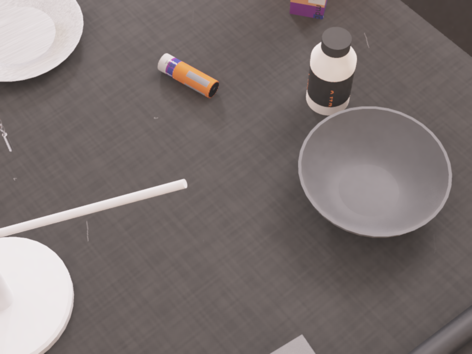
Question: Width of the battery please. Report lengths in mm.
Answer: 20 mm

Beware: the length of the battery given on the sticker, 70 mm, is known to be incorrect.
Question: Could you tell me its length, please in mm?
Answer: 73 mm

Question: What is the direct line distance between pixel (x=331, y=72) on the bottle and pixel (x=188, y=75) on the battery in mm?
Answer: 164 mm

